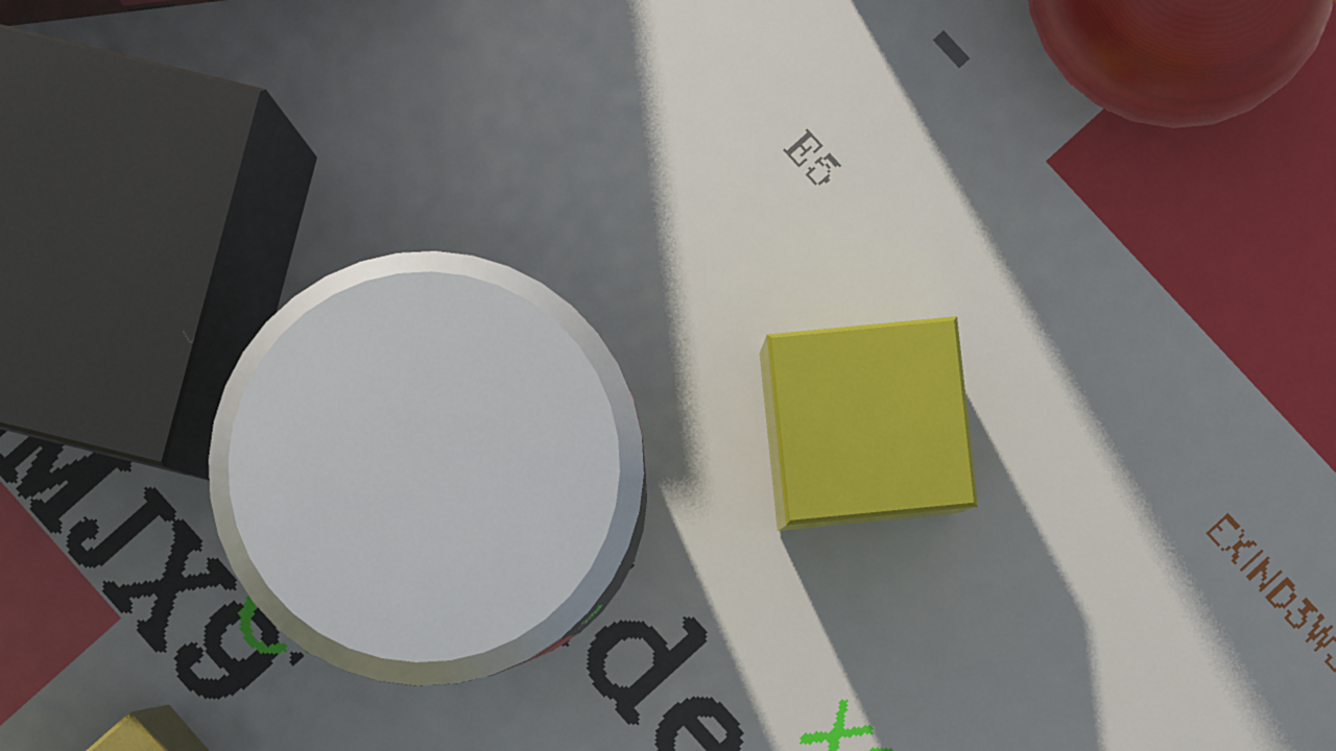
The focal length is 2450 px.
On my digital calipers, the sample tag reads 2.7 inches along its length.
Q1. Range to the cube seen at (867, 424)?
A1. Its depth is about 19.1 inches.

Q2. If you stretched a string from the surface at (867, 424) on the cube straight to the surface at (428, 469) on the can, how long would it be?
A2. Around 4.3 inches, point to point.

